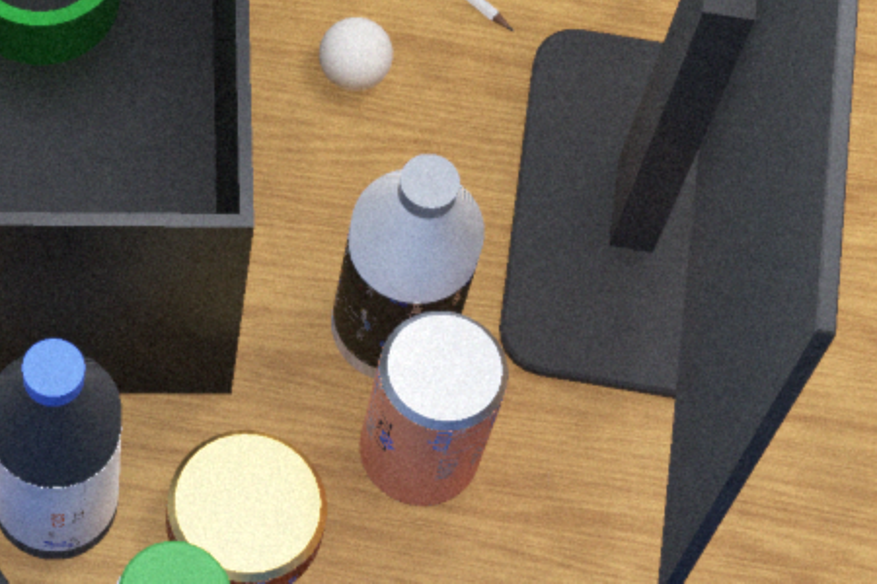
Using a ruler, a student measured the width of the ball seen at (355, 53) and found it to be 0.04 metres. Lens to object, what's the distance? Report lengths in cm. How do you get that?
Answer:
Real size = 4.0 cm (from the question)
Edge pixels: (320, 54), (392, 54)
Apparent size = 392 - 320 = 72 px
Focal length ≈ 2880 px
Distance = focal length * real size / apparent size = 2880 * 4.0 / 72 = 160.0 cm
